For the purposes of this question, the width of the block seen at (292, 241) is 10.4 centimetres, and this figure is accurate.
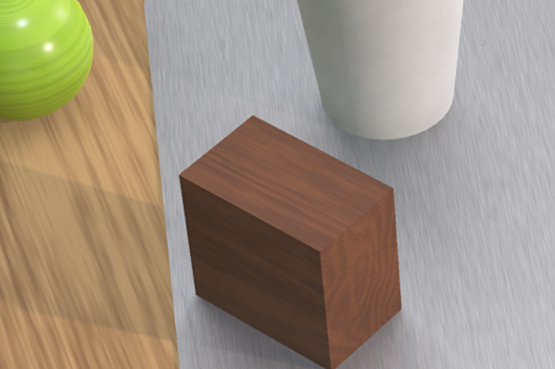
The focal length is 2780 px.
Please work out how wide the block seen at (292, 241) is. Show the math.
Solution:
True size = 10.4 cm (given)
There's nothing to calculate: the width is 10.4 cm.
